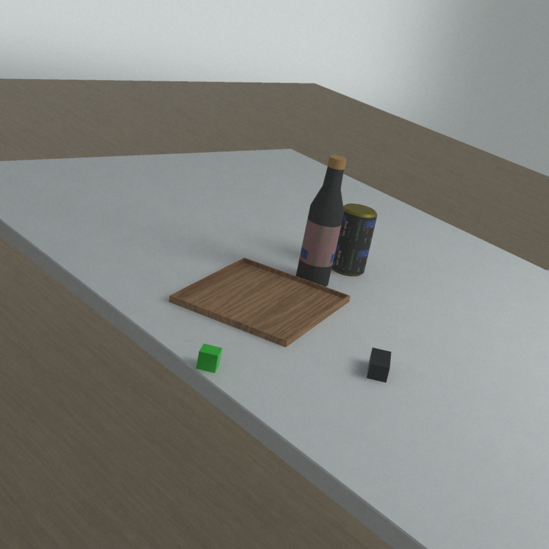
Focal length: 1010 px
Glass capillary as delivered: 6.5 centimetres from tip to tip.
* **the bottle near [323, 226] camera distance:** 174 centimetres
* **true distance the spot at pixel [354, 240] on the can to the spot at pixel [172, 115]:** 441 centimetres
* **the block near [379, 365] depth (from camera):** 148 centimetres
